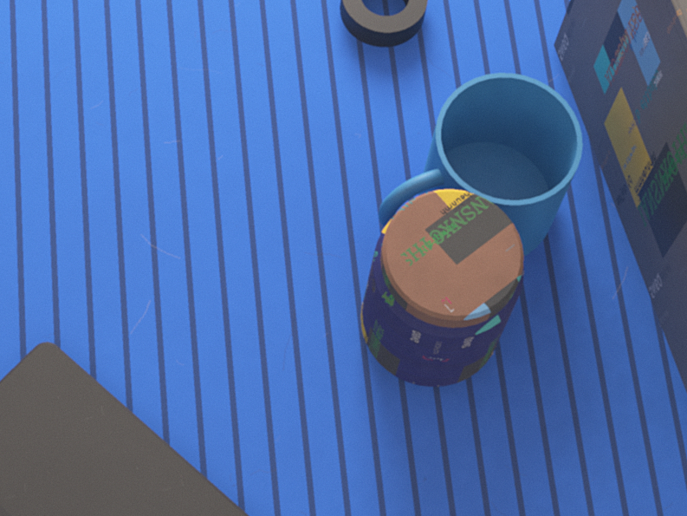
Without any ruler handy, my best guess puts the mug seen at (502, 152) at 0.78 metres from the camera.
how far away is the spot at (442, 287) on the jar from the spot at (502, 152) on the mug 0.181 metres
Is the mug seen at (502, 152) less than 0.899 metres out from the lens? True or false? False
